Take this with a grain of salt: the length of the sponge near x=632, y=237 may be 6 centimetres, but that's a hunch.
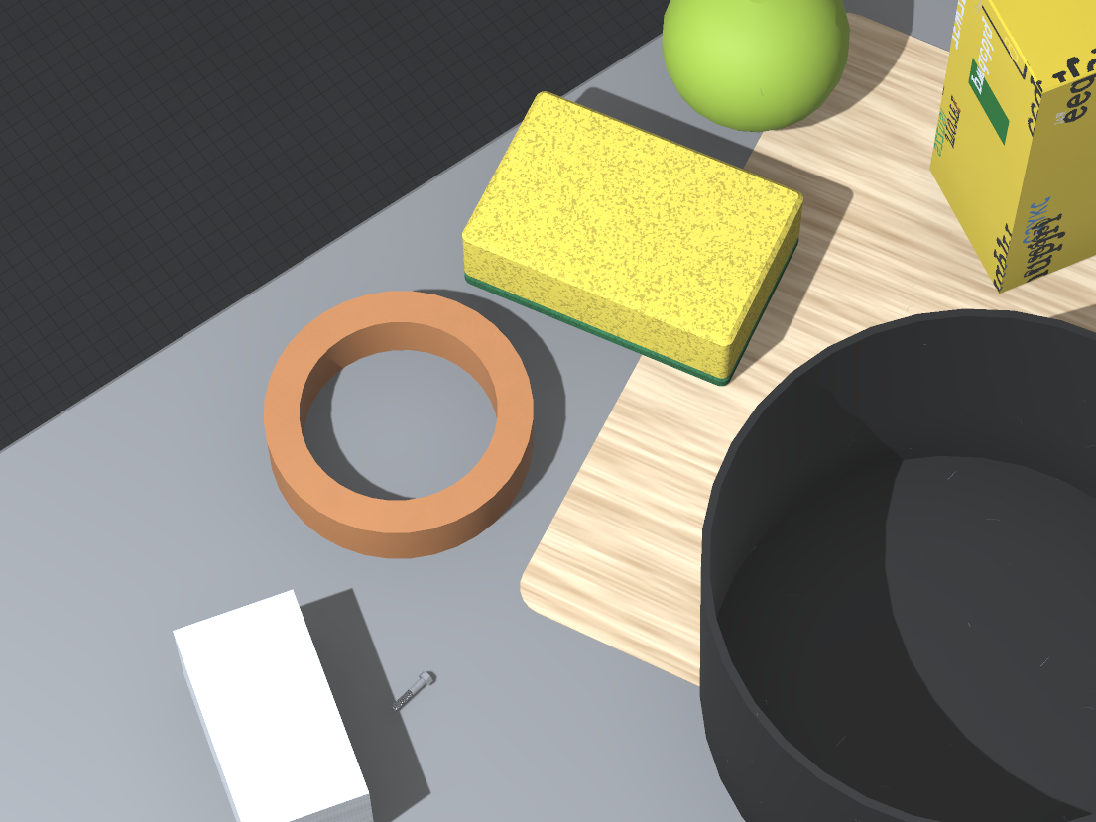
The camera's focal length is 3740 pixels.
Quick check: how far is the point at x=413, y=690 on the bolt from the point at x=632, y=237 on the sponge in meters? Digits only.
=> 0.2
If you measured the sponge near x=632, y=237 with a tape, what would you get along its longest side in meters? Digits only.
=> 0.12
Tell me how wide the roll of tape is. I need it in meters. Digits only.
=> 0.1
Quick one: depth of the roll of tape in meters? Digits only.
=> 1.45
